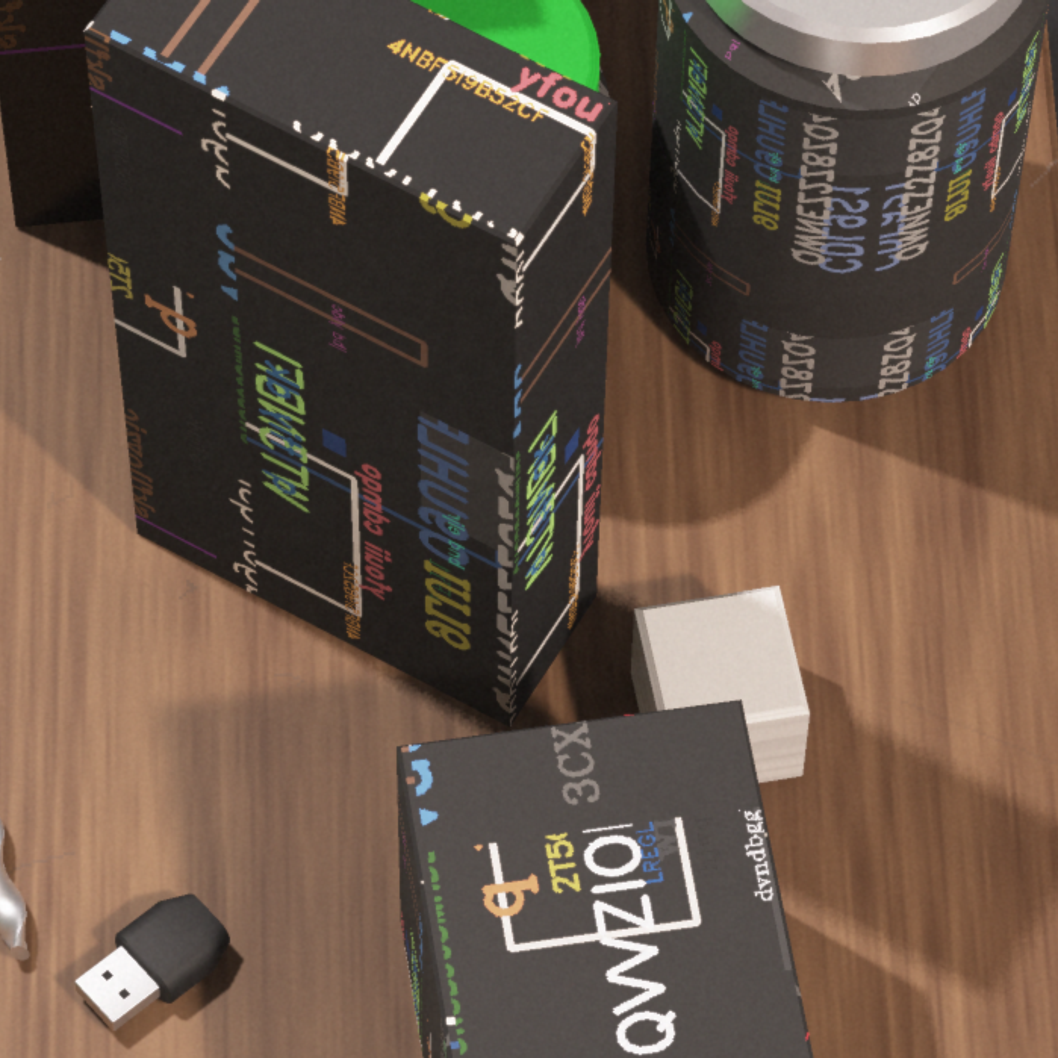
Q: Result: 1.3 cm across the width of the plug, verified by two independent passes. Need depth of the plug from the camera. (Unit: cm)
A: 79.6 cm.
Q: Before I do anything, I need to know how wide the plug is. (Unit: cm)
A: 1.3 cm.
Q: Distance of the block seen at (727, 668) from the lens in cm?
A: 80.5 cm.
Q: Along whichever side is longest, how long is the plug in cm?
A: 2.2 cm.
